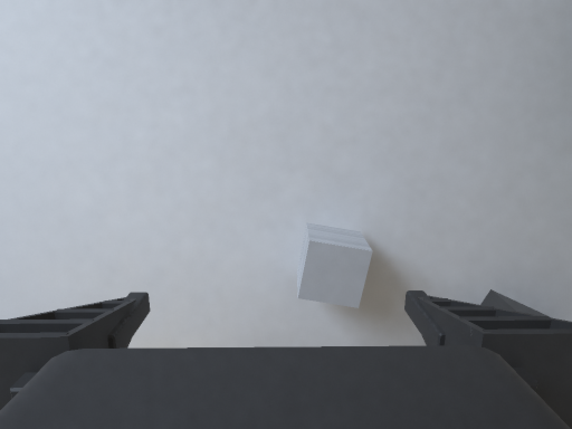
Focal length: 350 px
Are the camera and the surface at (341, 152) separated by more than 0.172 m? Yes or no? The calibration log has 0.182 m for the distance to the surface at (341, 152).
Yes
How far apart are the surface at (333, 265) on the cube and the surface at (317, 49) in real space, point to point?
0.103 m
